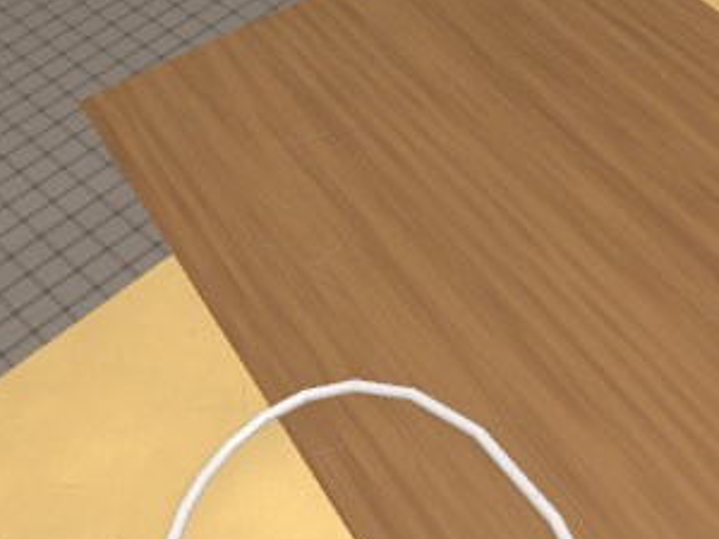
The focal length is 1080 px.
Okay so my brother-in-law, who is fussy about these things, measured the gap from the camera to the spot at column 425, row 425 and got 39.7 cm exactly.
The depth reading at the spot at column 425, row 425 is 39.7 cm.
